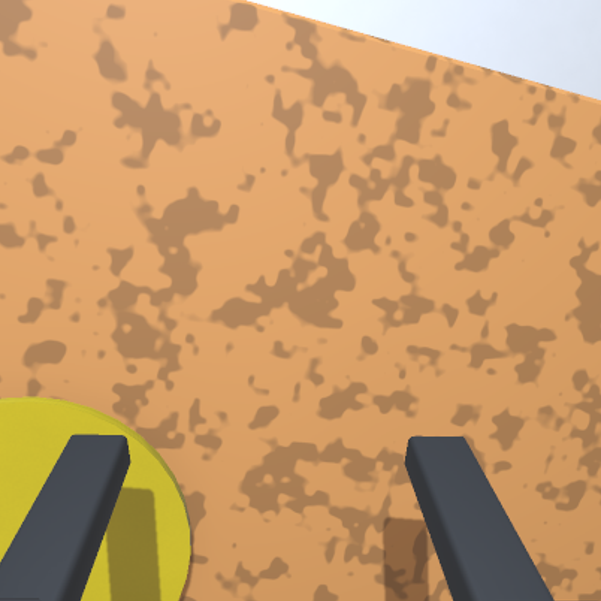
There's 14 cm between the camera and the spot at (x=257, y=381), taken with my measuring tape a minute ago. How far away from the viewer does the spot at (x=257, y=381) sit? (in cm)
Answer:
14 centimetres
